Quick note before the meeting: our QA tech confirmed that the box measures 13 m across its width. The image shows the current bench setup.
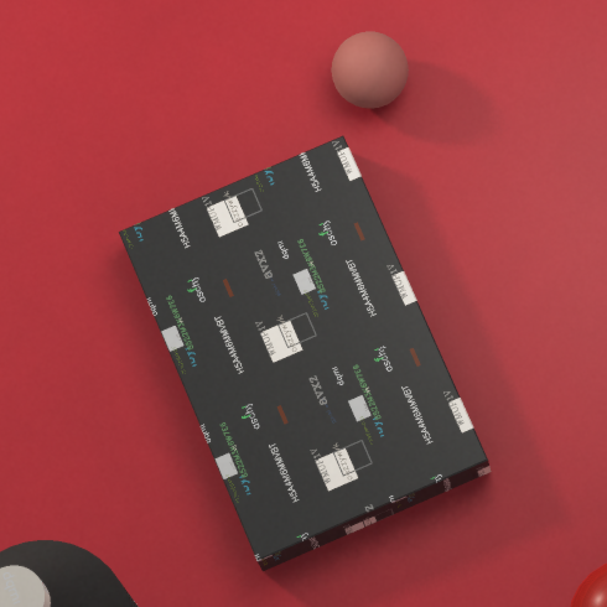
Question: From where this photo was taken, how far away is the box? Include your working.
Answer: 13 m can't be right, so I'll go by the picture.
True size ≈ 13.4 cm
Endpoints: (190, 401), (417, 304)
Size in pixels = √((417 - 190)² + (401 - 304)²) = 247 px
Focal length ≈ 3830 px
Depth = focal length × true size / size in pixels = 3830 × 13.4 / 247 = 207.8 cm
